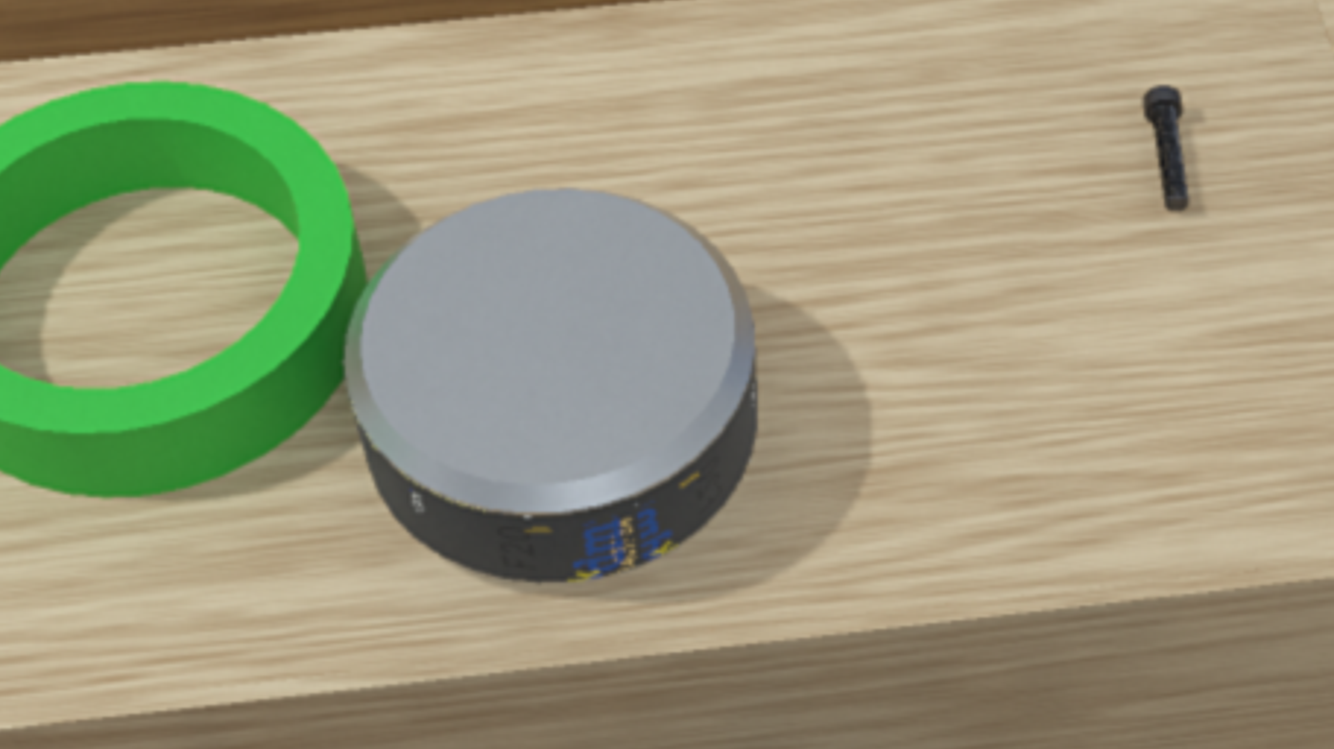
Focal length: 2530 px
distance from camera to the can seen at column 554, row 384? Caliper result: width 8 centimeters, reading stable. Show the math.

Real size ≈ 8.0 cm (as stated)
Opposite edges: (349, 386), (756, 386)
Size in pixels = 756 - 349 = 407 px
Distance = focal length · real size / size in pixels = 2530 · 8.0 / 407 = 49.7 cm
